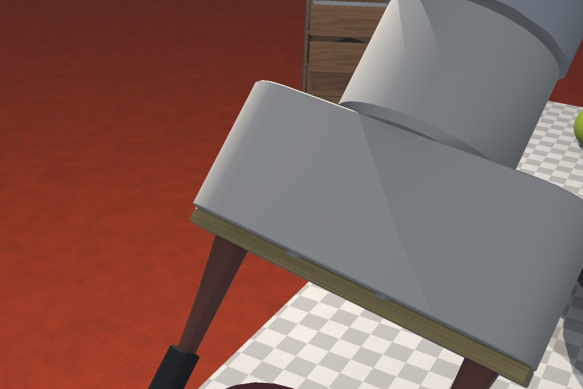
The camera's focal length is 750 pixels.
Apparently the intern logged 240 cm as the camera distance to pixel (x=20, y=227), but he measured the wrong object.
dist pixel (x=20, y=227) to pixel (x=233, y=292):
71 cm
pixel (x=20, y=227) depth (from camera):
218.2 cm
